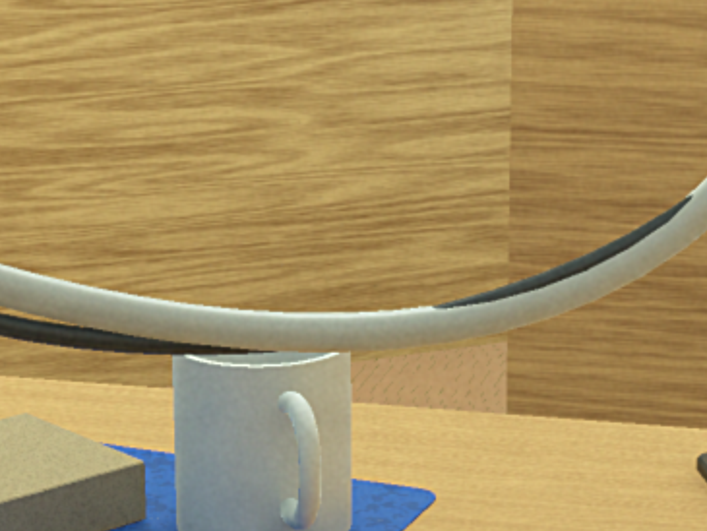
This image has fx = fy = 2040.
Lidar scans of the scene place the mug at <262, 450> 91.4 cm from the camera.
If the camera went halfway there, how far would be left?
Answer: 45.7 cm
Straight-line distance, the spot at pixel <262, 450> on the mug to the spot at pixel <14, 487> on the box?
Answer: 11.6 cm
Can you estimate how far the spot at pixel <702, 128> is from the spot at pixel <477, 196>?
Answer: 141 cm
